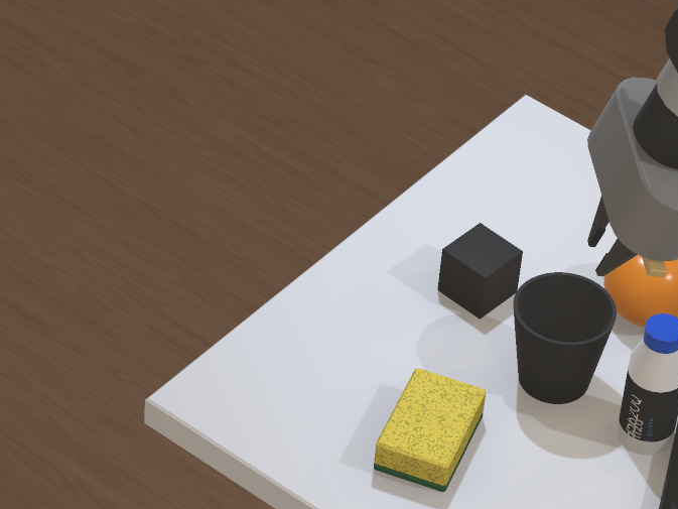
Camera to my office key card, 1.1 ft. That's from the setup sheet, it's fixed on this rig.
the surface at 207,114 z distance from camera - 13.2 ft
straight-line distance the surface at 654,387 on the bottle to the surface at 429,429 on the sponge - 0.6 ft
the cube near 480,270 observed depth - 8.1 ft
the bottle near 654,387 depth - 7.7 ft
